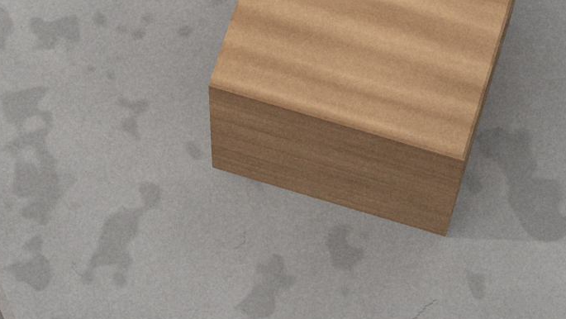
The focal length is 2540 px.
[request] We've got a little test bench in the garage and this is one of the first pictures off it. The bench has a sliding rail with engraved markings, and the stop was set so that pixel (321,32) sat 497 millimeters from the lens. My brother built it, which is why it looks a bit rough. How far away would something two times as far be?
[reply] 994 millimeters
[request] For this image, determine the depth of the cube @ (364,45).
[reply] Approximately 496 millimeters
